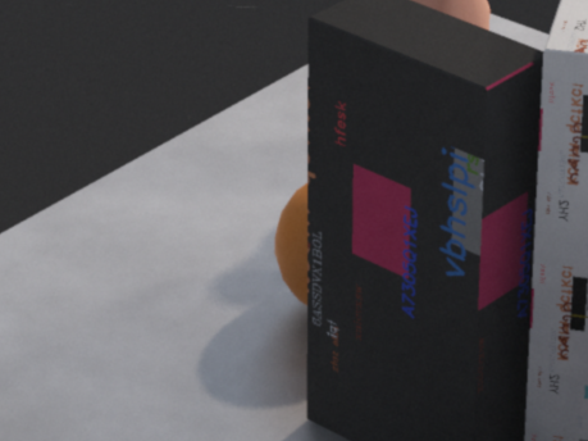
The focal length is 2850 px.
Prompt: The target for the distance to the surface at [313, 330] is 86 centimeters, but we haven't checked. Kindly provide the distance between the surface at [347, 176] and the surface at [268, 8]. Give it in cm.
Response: 184.7 centimeters

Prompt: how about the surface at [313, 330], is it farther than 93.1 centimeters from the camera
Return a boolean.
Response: True

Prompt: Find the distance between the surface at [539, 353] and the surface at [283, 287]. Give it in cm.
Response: 20.4 centimeters

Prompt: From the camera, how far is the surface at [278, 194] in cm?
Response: 137.2 centimeters

